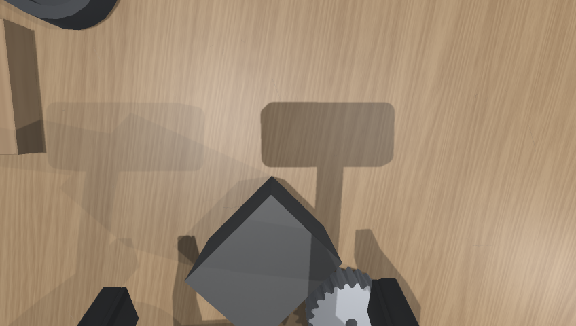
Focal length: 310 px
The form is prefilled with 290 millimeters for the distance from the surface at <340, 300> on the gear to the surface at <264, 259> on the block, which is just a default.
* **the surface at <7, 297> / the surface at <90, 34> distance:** 159 millimeters
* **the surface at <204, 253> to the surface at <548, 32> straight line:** 225 millimeters
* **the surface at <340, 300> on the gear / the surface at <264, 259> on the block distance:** 62 millimeters
